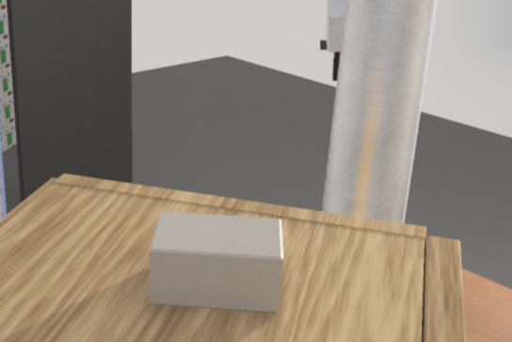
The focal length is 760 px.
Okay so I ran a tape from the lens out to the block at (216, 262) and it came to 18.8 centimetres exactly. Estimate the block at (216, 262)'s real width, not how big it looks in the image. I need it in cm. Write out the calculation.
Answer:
Depth ≈ 18.8 cm (given)
Edge pixels: (150, 257), (281, 266)
Apparent span = sqrt((281 - 150)^2 + (266 - 257)^2) = 131 px
True span = depth * apparent span / focal length = 18.8 * 131 / 760 = 3.2 cm
